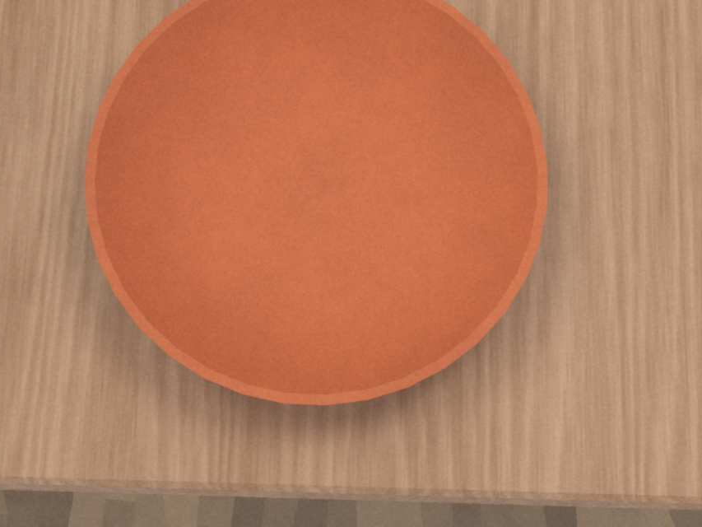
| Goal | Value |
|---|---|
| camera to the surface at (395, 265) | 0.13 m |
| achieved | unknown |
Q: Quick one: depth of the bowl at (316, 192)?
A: 0.396 m from the camera.
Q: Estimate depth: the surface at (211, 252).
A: Estimated at 0.391 m.
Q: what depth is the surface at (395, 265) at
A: Close to 0.391 m.
